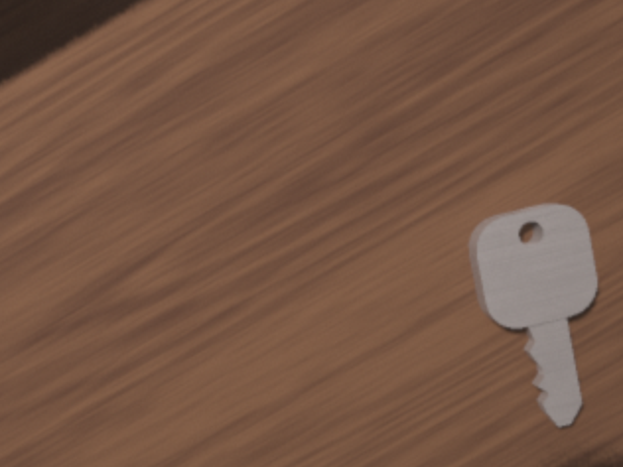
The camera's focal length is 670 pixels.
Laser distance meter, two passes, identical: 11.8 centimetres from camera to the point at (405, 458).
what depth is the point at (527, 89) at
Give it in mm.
116

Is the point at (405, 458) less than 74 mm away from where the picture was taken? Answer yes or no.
No

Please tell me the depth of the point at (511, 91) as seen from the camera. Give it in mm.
115

